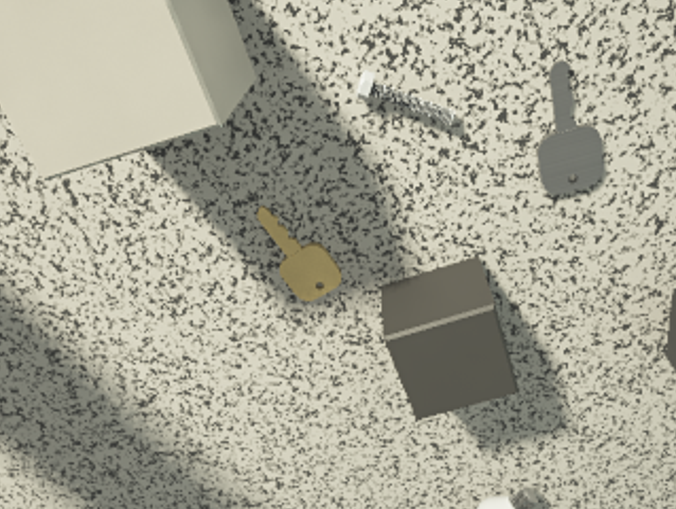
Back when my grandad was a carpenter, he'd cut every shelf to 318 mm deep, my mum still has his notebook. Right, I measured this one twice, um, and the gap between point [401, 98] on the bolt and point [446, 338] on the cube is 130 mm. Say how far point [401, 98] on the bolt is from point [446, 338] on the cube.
130 mm
